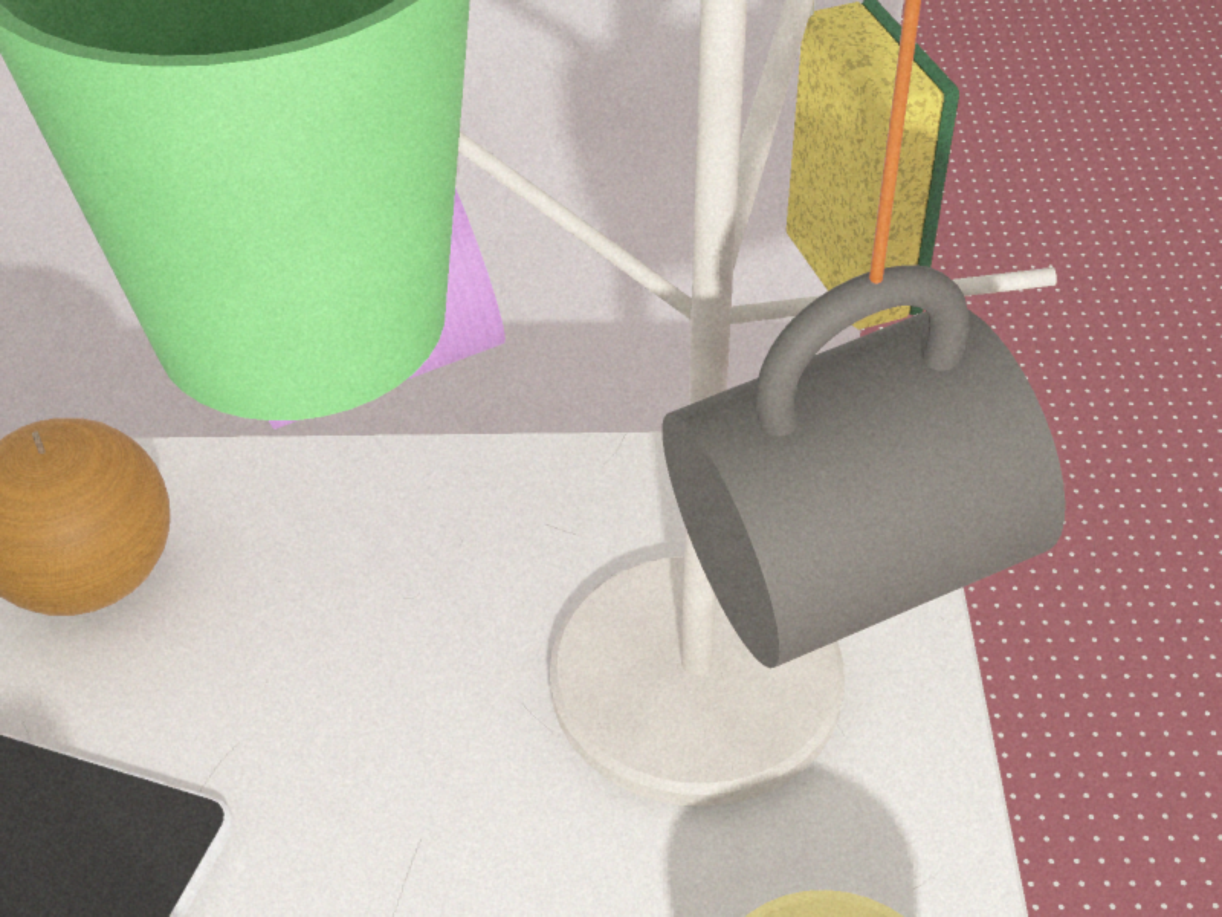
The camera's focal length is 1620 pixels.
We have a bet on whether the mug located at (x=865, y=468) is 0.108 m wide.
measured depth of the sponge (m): 0.615
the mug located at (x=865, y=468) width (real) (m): 0.103
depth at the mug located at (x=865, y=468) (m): 0.403
